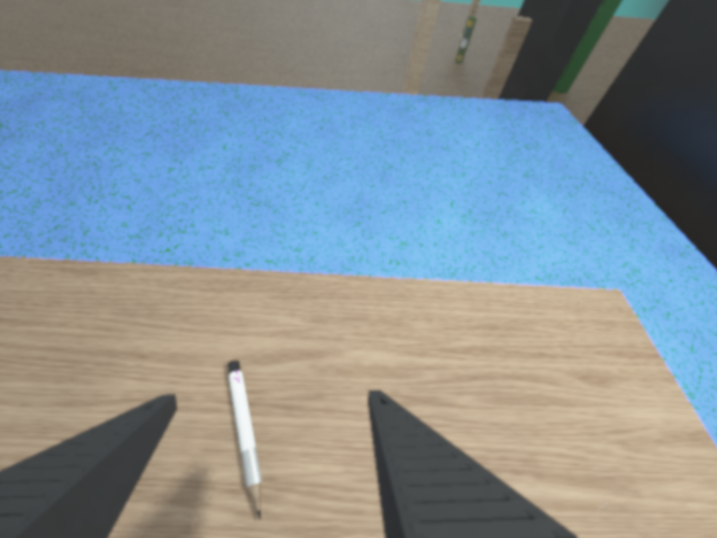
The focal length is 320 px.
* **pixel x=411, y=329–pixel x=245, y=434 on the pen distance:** 0.138m
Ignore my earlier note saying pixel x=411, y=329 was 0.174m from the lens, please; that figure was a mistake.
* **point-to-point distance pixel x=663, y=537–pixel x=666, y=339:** 0.152m
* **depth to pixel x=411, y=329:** 0.26m
